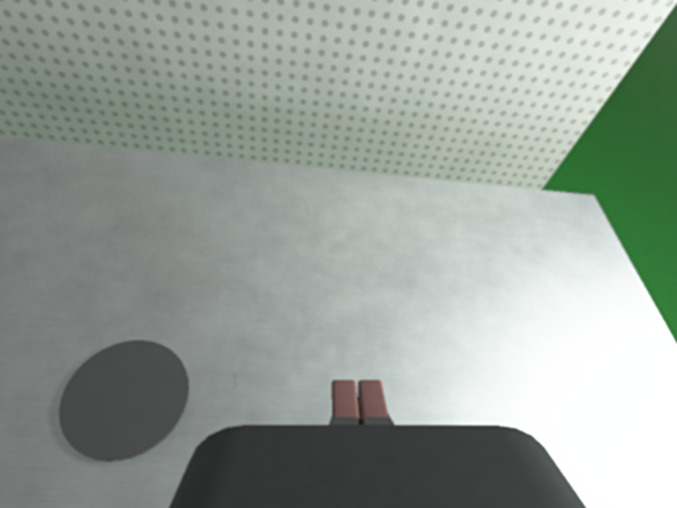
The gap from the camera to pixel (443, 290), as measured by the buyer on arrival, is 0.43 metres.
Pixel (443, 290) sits 0.43 metres from the camera.
